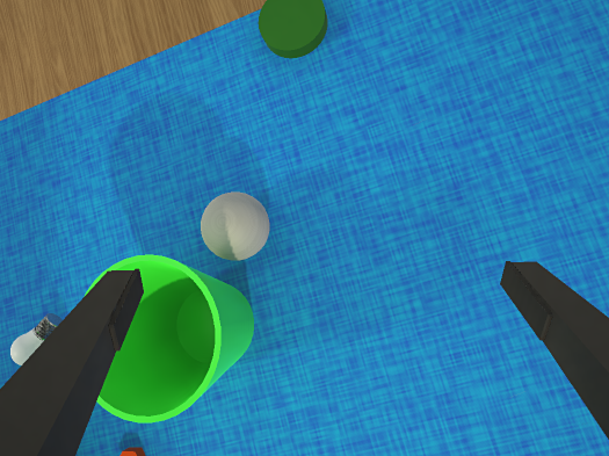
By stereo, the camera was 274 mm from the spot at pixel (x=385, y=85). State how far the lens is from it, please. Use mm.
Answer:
274 mm.
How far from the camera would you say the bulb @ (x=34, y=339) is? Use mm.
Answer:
282 mm.
